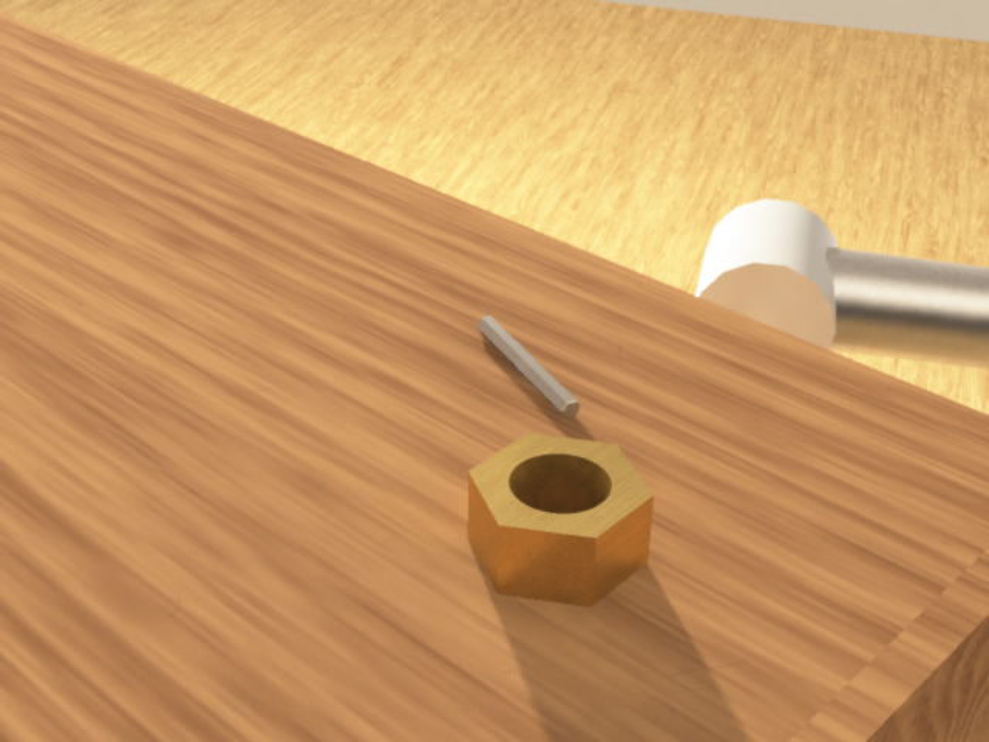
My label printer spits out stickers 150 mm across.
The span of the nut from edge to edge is 36 mm.
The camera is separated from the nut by 271 mm.
